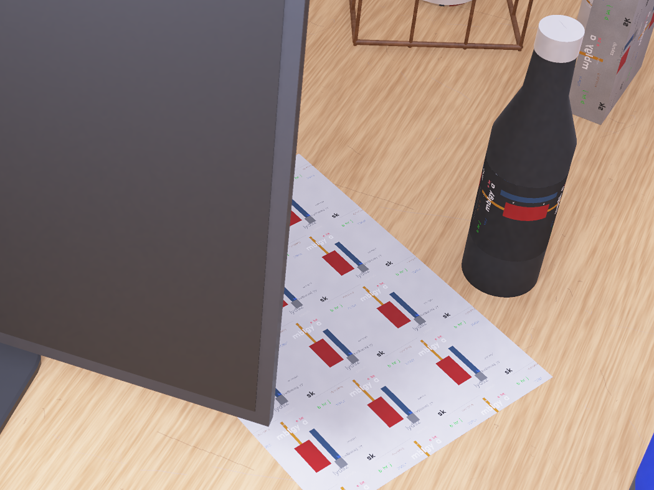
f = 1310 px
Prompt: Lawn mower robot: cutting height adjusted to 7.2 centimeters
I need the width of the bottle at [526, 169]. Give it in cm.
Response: About 5.8 cm.

